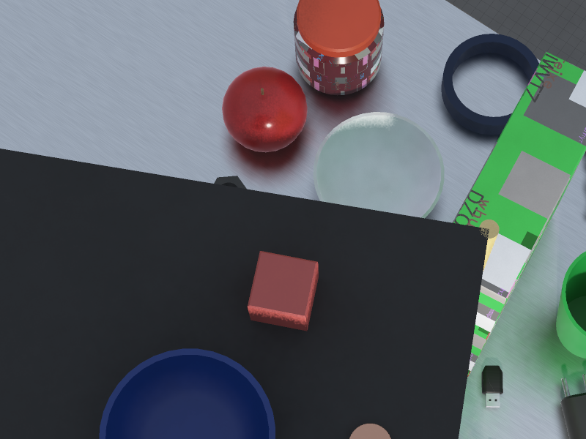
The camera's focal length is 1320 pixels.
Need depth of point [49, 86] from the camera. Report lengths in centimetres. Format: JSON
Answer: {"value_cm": 126.5}
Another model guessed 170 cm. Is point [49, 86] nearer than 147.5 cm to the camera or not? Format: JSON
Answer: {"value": true}
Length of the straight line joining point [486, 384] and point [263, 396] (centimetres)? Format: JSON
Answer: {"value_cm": 56.8}
